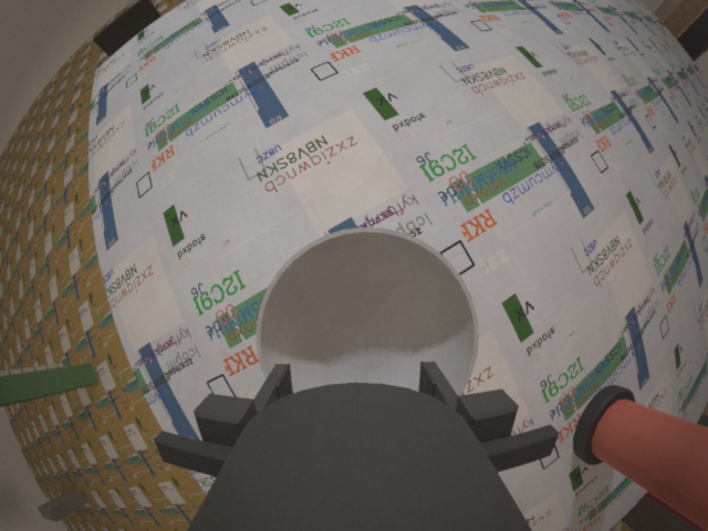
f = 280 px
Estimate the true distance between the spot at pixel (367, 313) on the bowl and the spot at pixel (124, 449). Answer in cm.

184 cm.

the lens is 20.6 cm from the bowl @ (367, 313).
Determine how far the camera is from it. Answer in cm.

20.6 cm.

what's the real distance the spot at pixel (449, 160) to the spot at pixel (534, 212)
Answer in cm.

9.1 cm.

